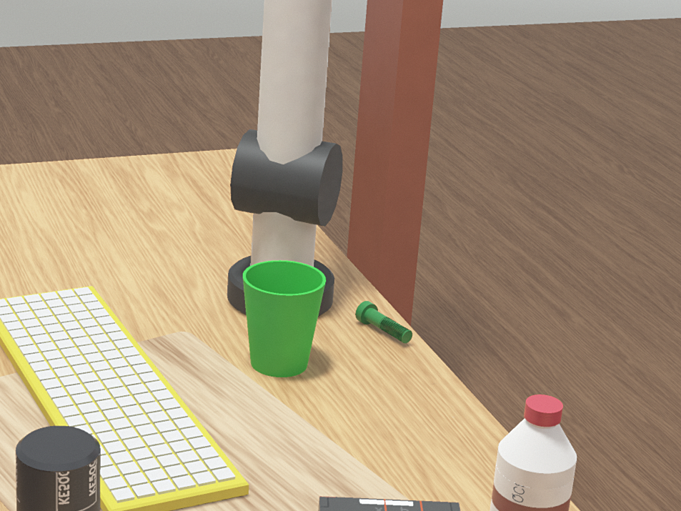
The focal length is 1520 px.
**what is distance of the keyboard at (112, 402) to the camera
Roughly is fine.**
around 146 centimetres

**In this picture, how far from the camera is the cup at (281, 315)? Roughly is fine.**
around 152 centimetres

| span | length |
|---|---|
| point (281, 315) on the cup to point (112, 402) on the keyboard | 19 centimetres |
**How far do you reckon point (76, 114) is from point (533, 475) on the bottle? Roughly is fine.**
around 393 centimetres

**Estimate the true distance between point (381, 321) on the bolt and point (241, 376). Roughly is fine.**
around 18 centimetres

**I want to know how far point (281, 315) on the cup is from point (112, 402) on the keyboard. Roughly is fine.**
19 centimetres

